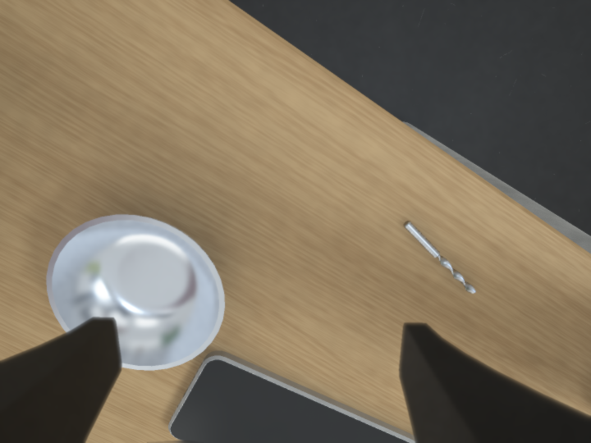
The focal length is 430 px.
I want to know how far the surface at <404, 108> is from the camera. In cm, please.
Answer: Somewhere near 101.3 centimeters.
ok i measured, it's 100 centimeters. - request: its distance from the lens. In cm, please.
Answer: 100 centimeters, as you mentioned.
